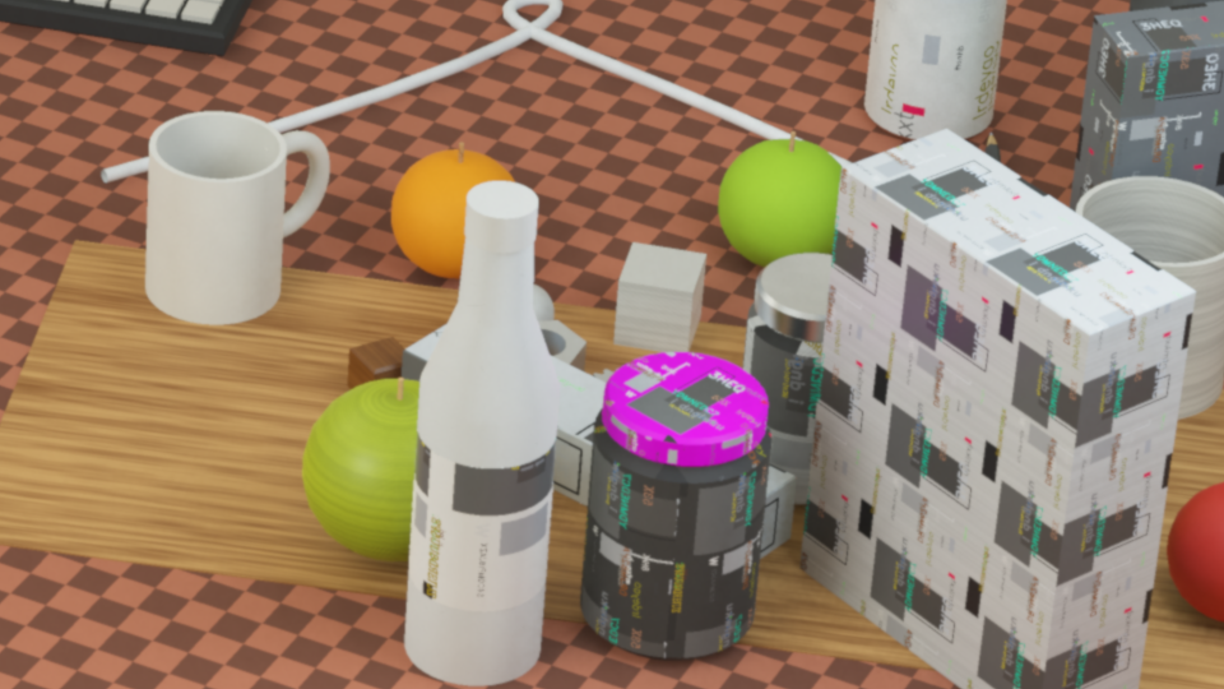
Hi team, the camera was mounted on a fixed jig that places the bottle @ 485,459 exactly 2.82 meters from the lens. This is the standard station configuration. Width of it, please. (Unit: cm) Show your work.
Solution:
Depth ~ 282.0 cm, as given
Edge pixels: (417, 428), (554, 437)
Span in the image = sqrt((554 - 417)**2 + (437 - 428)**2) = 137 px
Focal length ~ 5750 px
Real span = depth * span in the image / focal length = 282.0 * 137 / 5750 = 6.7 cm
